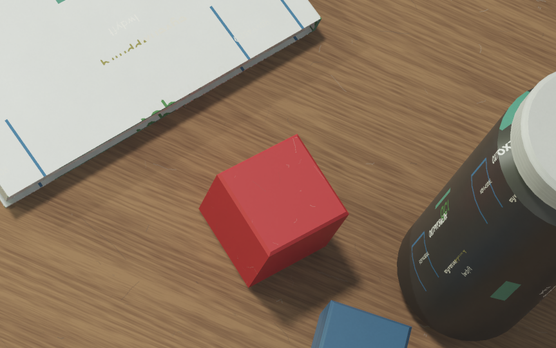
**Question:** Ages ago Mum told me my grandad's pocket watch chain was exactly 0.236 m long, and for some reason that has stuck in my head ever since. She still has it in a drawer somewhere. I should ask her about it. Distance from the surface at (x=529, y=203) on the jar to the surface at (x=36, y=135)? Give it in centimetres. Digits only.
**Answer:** 21.5

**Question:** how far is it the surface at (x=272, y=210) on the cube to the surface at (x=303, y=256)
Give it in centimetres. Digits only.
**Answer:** 4.2

